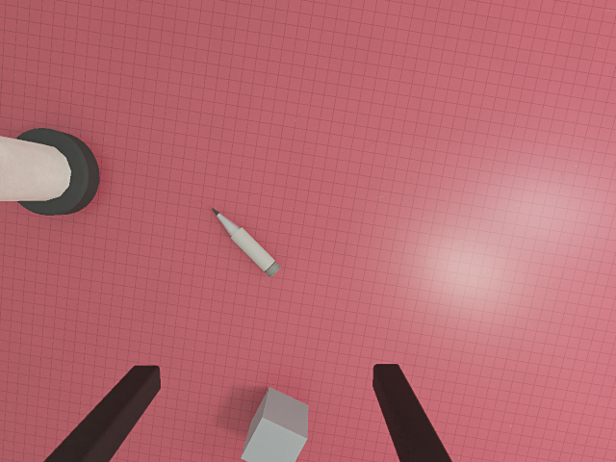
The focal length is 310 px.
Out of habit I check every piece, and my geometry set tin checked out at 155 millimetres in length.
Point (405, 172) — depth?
334 millimetres

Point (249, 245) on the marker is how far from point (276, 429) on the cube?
187 millimetres

